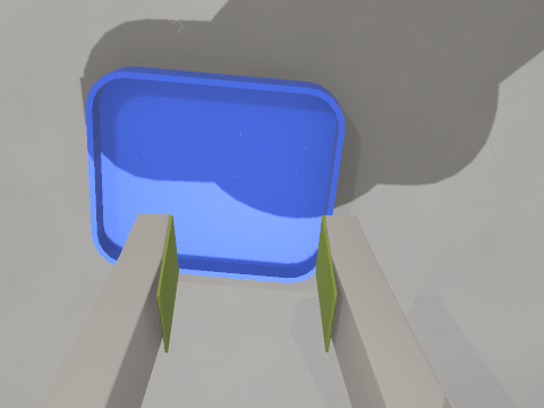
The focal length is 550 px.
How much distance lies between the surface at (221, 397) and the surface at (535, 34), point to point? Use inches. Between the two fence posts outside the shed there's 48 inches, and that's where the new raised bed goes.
7.9
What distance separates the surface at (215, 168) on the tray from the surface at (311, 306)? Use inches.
2.9
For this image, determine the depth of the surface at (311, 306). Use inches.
9.3
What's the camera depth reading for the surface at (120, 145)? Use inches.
8.1
